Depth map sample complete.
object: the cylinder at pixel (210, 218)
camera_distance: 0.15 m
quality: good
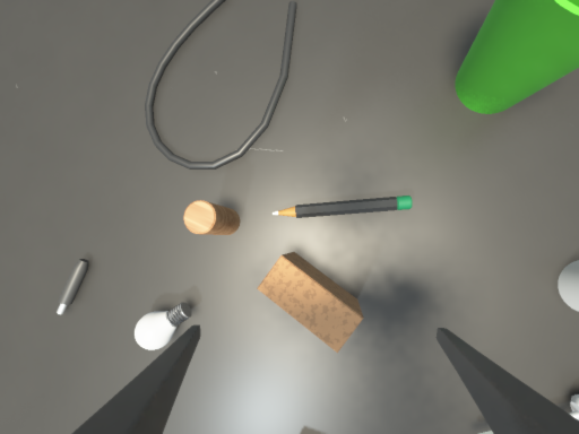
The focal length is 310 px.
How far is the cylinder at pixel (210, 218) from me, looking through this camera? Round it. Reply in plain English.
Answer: According to the information above, 0.15 m.
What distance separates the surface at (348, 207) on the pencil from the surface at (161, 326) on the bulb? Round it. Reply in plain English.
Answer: Straight line: 0.12 m.
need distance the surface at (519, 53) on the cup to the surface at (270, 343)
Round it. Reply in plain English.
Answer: I get 0.18 m.
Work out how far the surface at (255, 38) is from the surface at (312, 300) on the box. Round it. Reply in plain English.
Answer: Straight line: 0.16 m.
